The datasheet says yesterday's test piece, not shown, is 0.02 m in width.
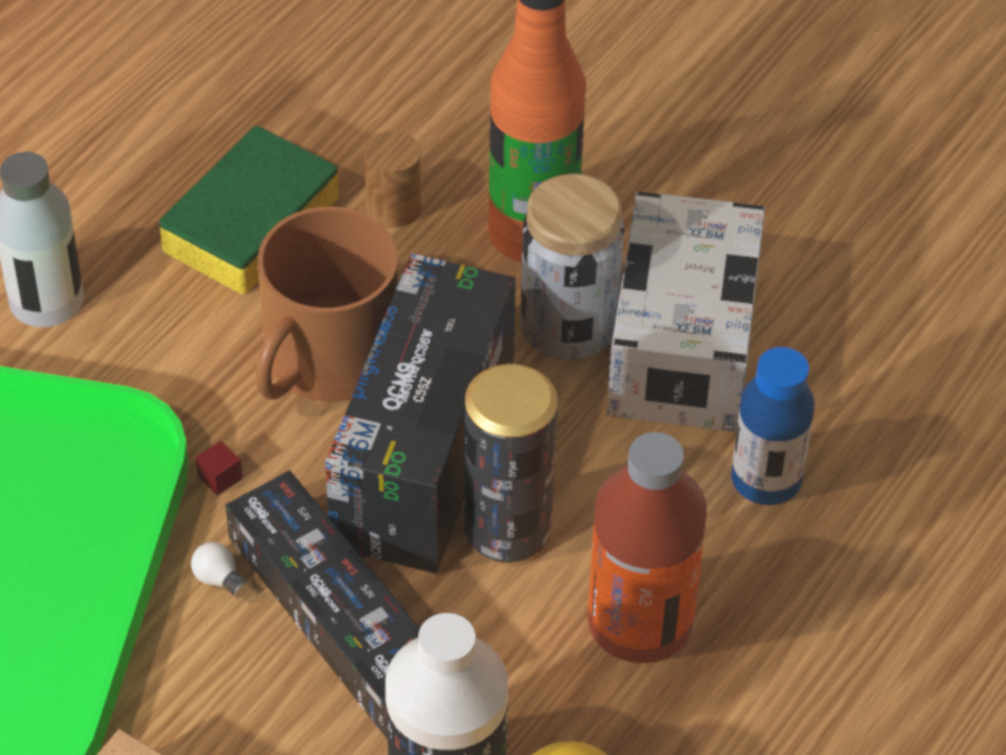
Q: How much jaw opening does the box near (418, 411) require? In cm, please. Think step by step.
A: Distance from the camera ≈ 164.3 cm
Edge pixels: (356, 386), (465, 425)
Span in the image = √((465 - 356)² + (425 - 386)²) = 116 px
Focal length ≈ 2770 px
Real span = distance from the camera · span in the image / focal length = 164.3 · 116 / 2770 = 6.9 cm
